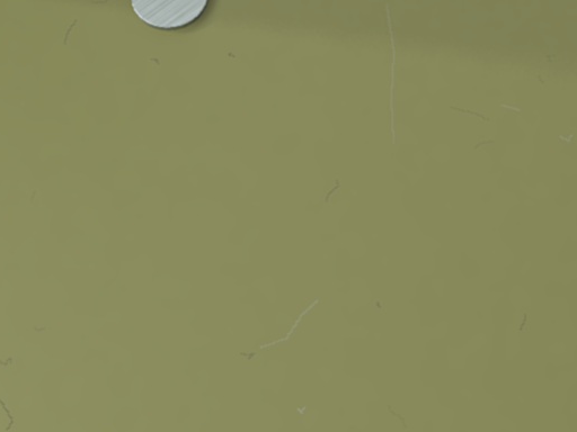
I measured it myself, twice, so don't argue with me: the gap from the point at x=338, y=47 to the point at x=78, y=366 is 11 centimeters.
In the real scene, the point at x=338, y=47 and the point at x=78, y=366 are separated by 11 centimeters, point to point.
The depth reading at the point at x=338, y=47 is 64 centimeters.
